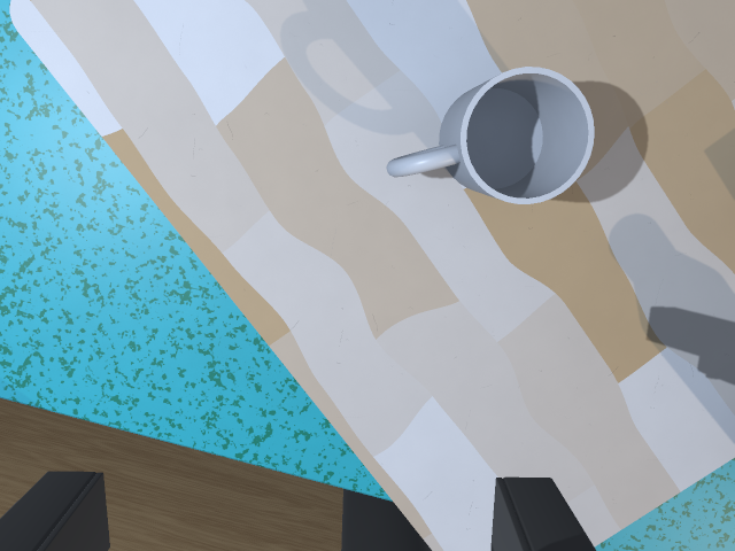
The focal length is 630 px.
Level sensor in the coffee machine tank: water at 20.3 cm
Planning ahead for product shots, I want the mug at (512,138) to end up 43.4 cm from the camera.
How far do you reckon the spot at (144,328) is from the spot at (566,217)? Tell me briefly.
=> Roughly 28.3 cm in a straight line.
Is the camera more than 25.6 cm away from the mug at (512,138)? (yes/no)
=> Yes.
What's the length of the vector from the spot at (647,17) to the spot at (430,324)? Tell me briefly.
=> About 22.9 cm, straight-line.
